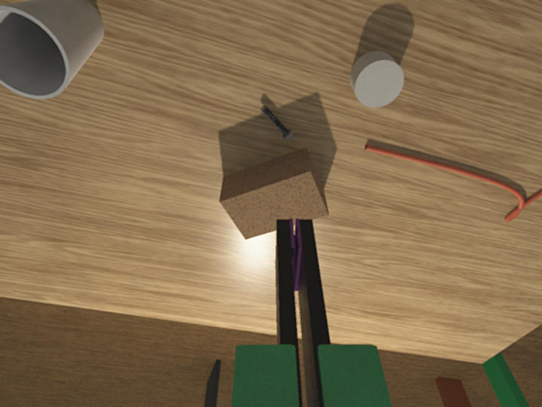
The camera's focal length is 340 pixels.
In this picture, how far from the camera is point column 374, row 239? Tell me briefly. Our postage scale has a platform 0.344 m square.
0.55 m.

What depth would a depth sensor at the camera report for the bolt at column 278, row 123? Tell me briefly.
Depth: 0.405 m.

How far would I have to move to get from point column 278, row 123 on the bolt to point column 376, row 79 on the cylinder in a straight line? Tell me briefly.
0.119 m

